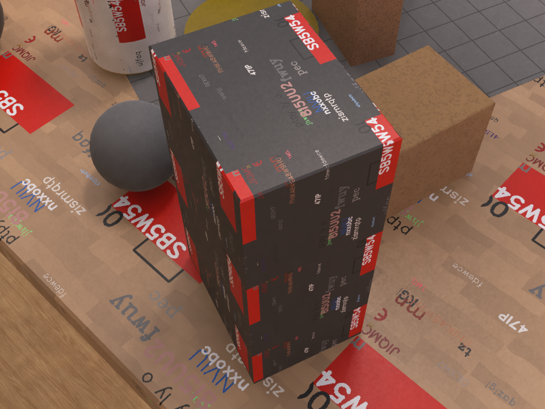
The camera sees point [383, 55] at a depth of 20.4 inches.
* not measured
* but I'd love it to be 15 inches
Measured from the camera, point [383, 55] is 20.4 inches away.
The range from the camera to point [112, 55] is 19.4 inches.
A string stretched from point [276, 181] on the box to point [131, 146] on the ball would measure 7.2 inches.
